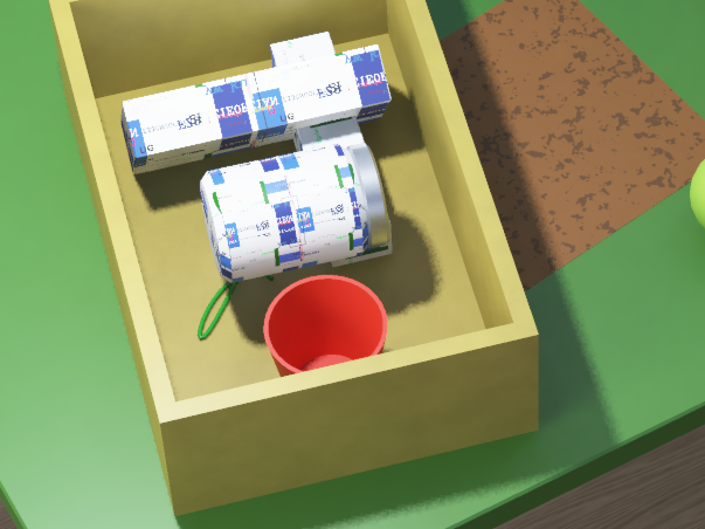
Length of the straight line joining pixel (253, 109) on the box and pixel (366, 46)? ~0.16 m
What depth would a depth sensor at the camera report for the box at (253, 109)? ~2.61 m
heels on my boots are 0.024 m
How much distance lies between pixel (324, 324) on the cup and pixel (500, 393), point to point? ~0.14 m
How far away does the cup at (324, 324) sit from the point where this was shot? ~2.56 m
